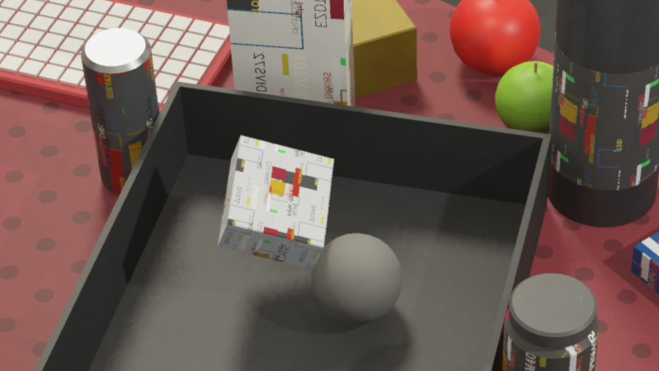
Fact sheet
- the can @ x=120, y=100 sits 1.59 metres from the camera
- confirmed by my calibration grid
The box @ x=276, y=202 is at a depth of 1.51 metres.
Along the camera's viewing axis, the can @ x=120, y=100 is 1.59 metres out.
